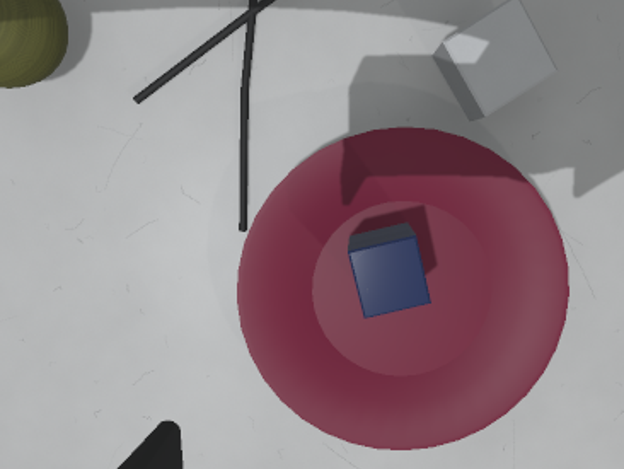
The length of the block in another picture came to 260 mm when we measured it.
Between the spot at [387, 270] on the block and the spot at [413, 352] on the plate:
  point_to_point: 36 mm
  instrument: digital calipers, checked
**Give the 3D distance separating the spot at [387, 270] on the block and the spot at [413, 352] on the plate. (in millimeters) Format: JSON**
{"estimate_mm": 36}

